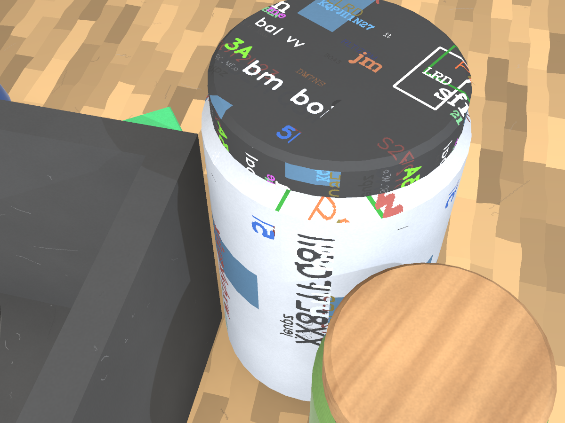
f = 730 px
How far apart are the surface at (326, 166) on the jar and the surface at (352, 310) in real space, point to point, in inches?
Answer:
approx. 1.8 inches
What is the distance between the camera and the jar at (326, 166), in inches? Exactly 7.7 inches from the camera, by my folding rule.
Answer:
7.7 inches
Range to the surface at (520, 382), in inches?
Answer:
approx. 7.7 inches
